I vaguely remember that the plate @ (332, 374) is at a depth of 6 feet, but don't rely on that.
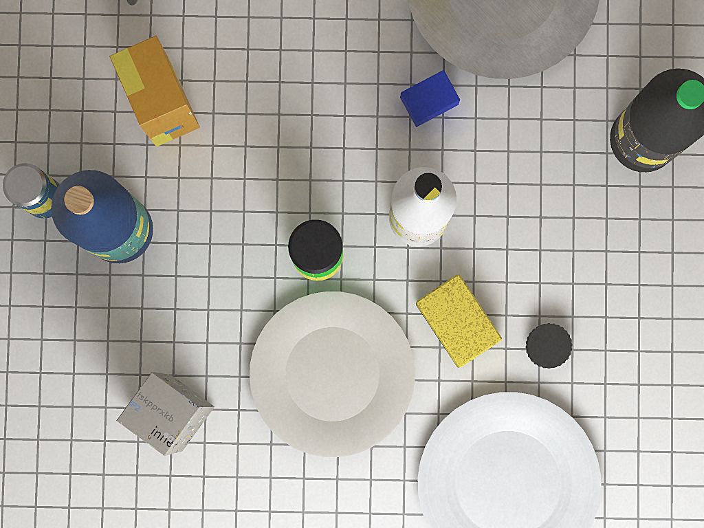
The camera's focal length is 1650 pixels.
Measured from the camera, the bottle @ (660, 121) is 6 feet away.
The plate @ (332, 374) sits 7 feet from the camera.
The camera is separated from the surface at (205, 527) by 7 feet.
